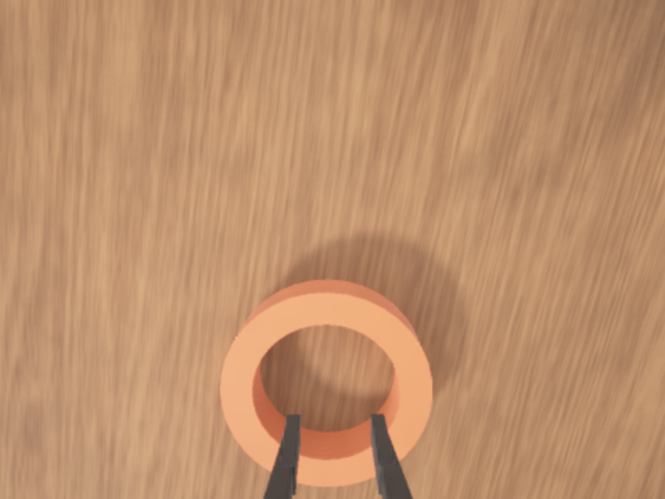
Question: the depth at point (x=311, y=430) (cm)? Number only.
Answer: 25.4

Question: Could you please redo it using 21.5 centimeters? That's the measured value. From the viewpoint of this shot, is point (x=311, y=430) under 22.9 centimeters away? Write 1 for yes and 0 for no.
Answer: 1

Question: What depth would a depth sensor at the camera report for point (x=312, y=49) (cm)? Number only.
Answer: 18

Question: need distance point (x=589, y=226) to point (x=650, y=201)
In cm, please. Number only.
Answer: 2.7

